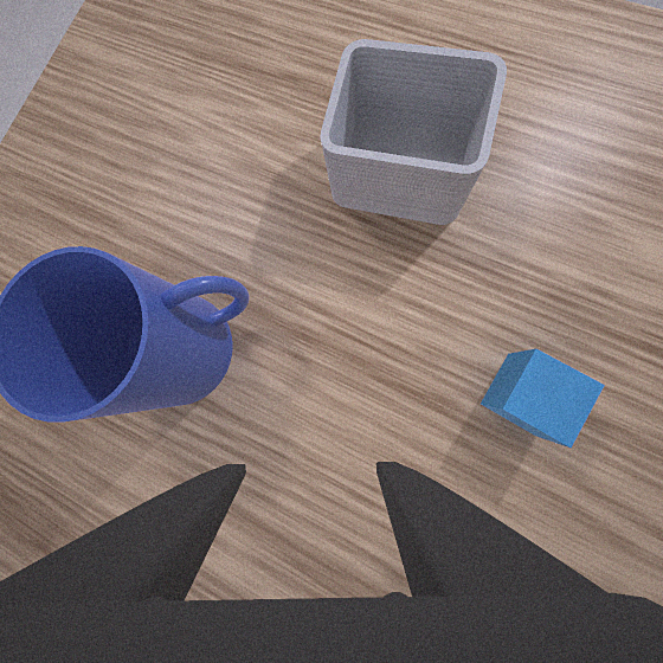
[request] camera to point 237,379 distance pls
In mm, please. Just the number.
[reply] 265
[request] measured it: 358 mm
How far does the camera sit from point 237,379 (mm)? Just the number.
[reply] 358
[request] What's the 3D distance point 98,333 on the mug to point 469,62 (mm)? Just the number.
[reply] 415
